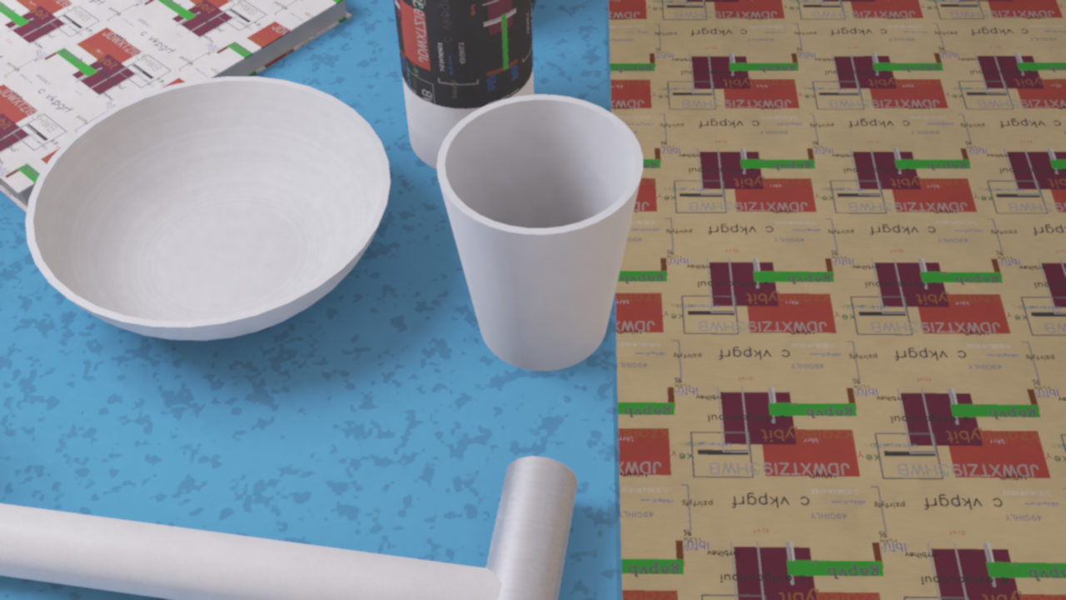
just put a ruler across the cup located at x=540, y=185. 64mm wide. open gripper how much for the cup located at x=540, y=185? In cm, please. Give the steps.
Physical size = 6.4 cm (given)
Answer: 6.4 cm
